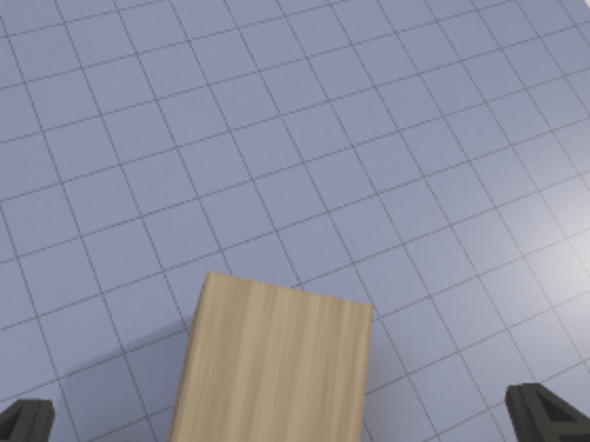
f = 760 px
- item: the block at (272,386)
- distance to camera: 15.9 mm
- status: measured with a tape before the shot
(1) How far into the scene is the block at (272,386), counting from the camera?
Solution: Roughly 15.9 cm. The 15.9 mm figure must have the wrong number or unit.
